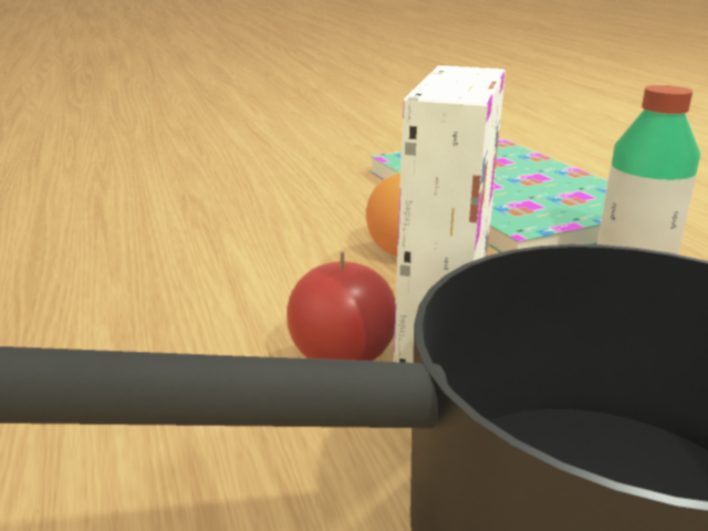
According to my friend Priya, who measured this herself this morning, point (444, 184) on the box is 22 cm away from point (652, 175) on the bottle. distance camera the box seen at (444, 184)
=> 31.2 cm.
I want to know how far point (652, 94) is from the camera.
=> 45.9 cm.
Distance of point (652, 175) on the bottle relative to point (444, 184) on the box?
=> 22 cm.
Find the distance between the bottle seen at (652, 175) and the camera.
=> 46.3 cm.
